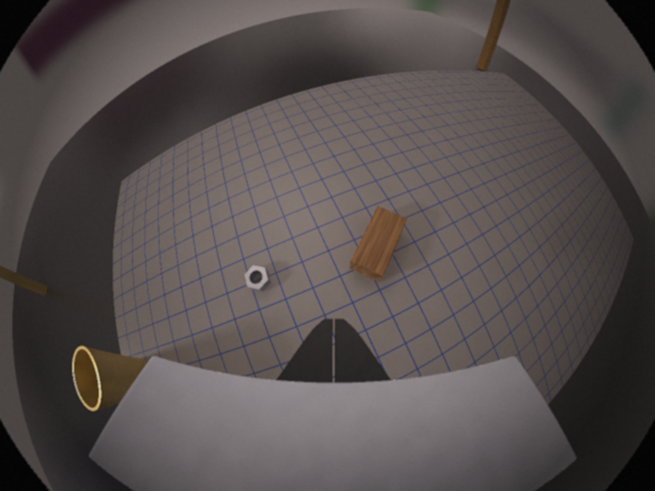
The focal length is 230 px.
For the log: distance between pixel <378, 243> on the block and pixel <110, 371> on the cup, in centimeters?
33 centimetres

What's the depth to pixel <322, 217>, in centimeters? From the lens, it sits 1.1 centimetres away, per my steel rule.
That 1.1 centimetres doesn't fit this picture. I'd estimate 29 centimetres.

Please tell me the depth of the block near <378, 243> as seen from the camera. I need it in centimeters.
24 centimetres

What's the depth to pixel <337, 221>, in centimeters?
28 centimetres

